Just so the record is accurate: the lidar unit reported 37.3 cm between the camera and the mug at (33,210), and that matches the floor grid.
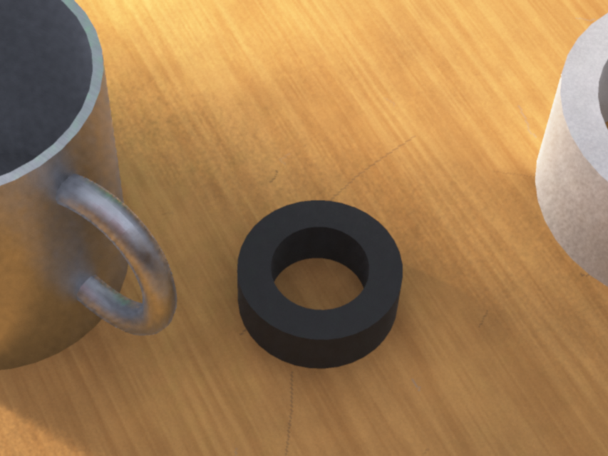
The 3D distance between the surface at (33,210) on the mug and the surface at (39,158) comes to 1.8 cm.
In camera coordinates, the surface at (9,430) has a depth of 42 cm.
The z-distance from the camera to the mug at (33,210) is 37.3 cm.
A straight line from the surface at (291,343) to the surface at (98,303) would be 6.2 cm long.
